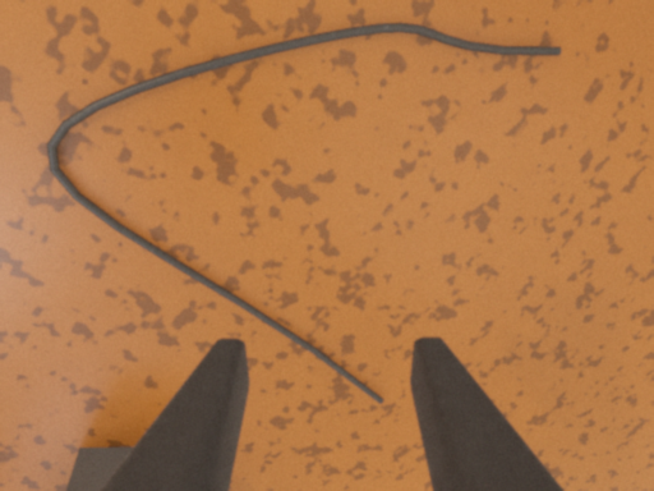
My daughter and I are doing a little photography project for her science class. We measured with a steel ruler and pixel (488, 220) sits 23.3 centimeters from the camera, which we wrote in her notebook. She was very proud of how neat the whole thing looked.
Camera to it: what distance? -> 23.3 centimeters
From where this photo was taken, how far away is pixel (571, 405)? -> 31.3 centimeters
